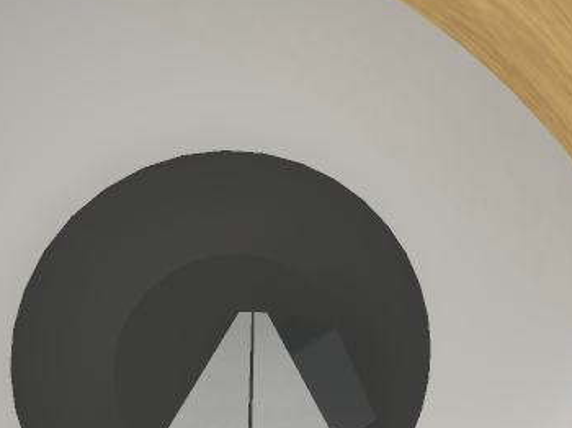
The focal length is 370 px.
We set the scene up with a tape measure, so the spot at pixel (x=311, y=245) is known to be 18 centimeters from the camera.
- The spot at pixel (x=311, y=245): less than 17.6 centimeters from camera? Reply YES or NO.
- NO
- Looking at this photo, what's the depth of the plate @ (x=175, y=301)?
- 15.8 centimeters
